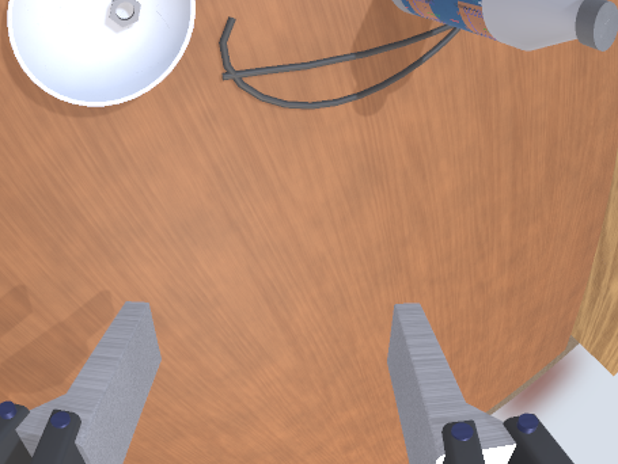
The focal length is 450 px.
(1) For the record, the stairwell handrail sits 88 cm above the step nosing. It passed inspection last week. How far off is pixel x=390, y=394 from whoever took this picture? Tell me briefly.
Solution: Maybe 72 cm.
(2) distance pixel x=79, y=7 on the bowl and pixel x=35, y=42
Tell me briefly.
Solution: About 4 cm apart.
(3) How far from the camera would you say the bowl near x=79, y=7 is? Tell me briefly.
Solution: Roughly 24 cm.
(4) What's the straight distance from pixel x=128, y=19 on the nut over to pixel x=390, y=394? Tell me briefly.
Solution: Roughly 68 cm in a straight line.
